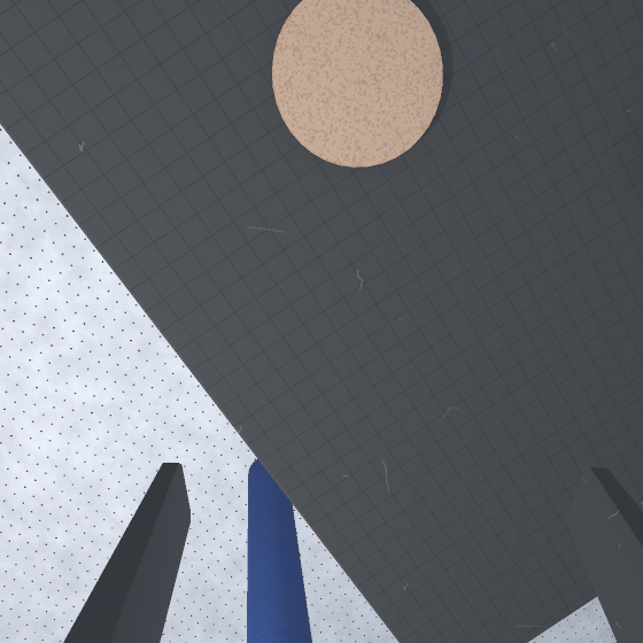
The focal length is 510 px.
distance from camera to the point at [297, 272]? ~0.306 metres
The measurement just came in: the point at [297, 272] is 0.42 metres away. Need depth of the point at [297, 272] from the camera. 0.42 metres
